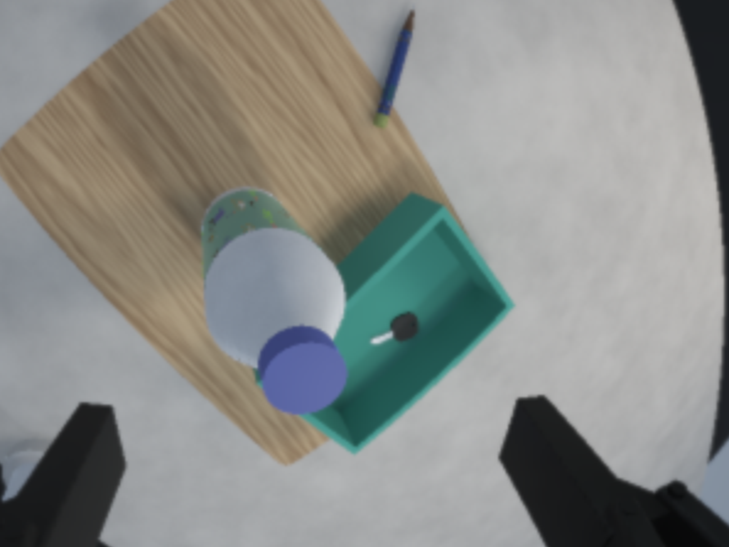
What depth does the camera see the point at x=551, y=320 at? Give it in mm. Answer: 483
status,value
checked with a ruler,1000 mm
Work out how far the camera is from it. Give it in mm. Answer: 1000
